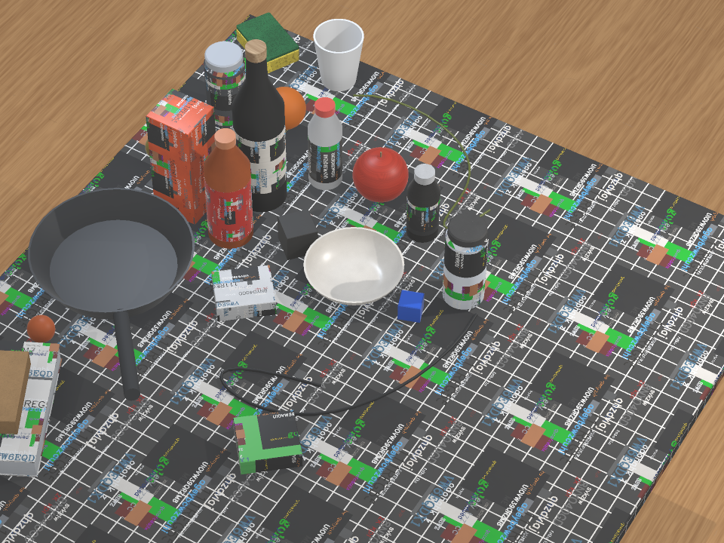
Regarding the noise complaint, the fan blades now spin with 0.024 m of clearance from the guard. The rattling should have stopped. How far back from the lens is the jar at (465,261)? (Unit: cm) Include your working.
True size ≈ 5.8 cm
Edges: (444, 260), (486, 262)
Size in the image = √((486 − 444)² + (262 − 260)²) = 42 px
Focal length ≈ 2100 px
Distance = focal length × true size / size in the image = 2100 × 5.8 / 42 = 290.0 cm
